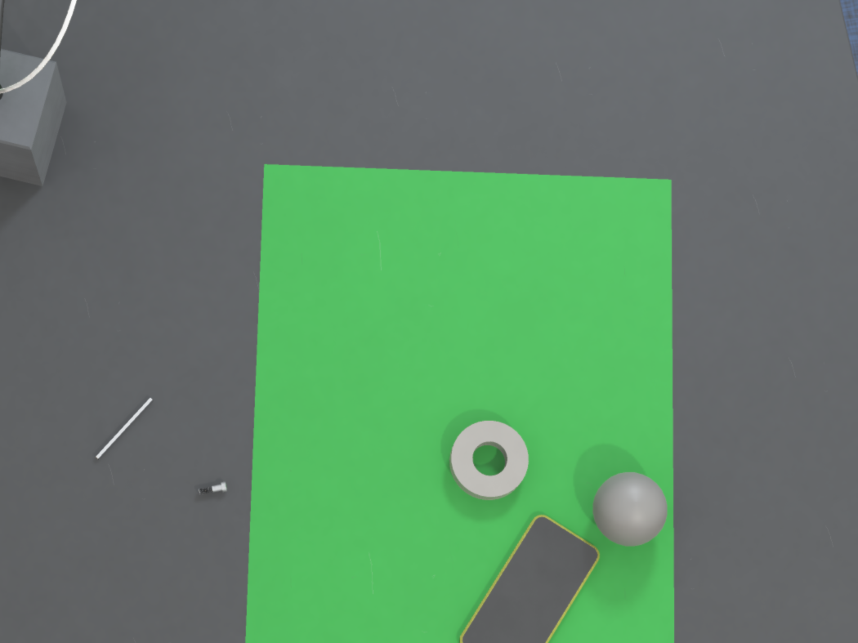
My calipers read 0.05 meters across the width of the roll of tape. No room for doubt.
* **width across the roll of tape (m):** 0.05
